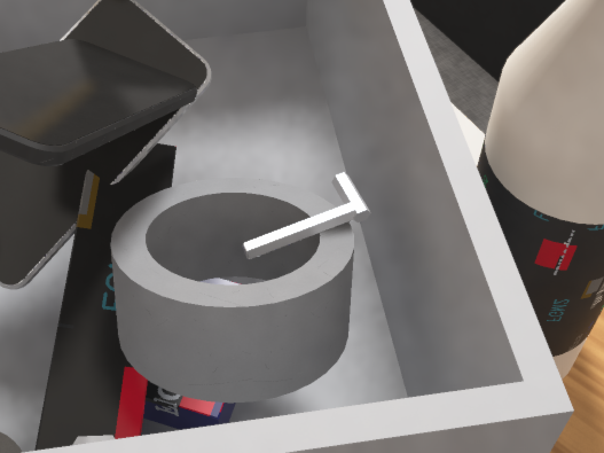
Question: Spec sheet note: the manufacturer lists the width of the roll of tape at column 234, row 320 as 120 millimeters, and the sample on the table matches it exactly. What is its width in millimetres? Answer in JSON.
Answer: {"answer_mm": 120}

